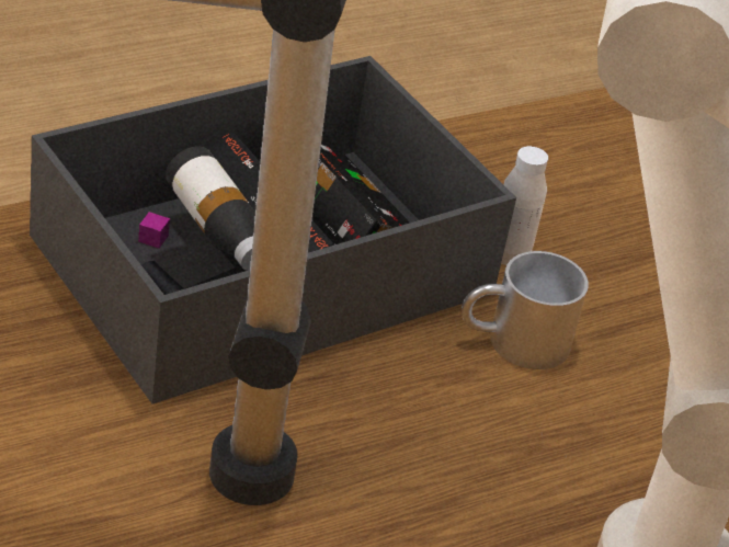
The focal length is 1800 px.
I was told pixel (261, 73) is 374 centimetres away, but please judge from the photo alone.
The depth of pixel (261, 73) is 333 centimetres.
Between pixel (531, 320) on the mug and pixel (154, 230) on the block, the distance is 38 centimetres.
